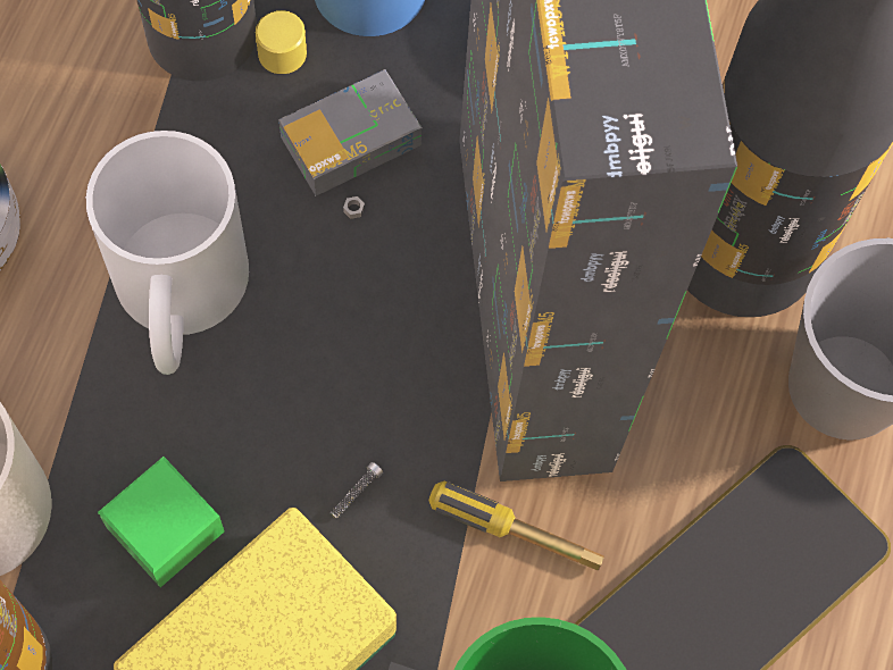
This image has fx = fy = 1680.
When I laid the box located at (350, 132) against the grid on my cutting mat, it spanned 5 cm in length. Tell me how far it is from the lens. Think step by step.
Actual span: about 5.0 cm (your figure)
Edges: (294, 159), (407, 104)
Span in pixels = sqrt((407 - 294)^2 + (159 - 104)^2) = 126 px
Distance = focal length * actual span / span in pixels = 1680 * 5.0 / 126 = 66.7 cm
